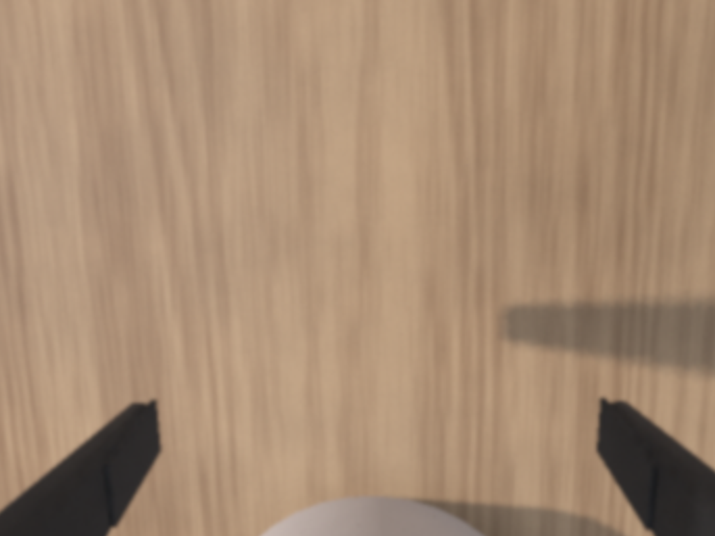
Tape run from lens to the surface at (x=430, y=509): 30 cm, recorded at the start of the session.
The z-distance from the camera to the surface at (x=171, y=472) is 30 cm.
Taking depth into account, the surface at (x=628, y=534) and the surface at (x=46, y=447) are 25 cm apart.
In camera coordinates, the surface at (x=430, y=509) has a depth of 30 cm.
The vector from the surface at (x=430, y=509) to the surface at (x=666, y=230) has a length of 15 cm.
